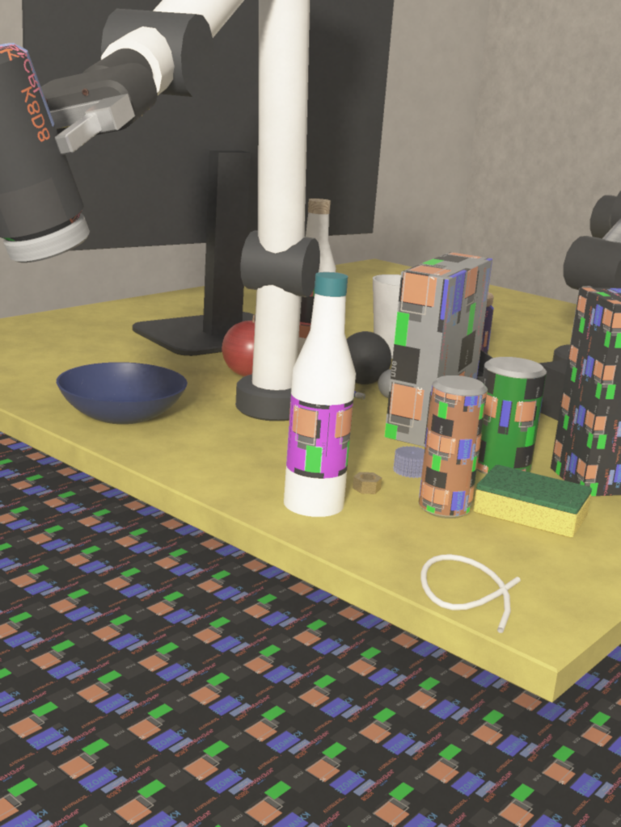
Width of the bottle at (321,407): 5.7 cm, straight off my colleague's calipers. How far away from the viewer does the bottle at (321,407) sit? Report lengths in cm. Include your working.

Physical span = 5.7 cm, as given
Opposite edges: (291, 391), (353, 396)
Span in the image = sqrt((353 - 291)^2 + (396 - 391)^2) = 62 px
Focal length: about 1020 px
Depth = focal length * physical span / span in the image = 1020 * 5.7 / 62 = 93.8 cm
